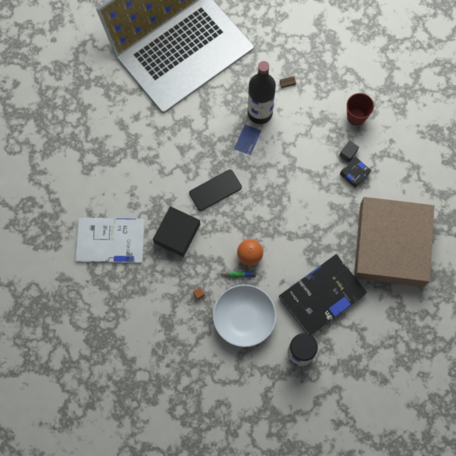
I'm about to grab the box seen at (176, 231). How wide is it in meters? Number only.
0.1
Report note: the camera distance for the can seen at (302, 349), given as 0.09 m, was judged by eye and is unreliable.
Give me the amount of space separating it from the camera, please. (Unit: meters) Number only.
2.25
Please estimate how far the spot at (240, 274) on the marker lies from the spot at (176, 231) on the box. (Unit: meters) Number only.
0.22
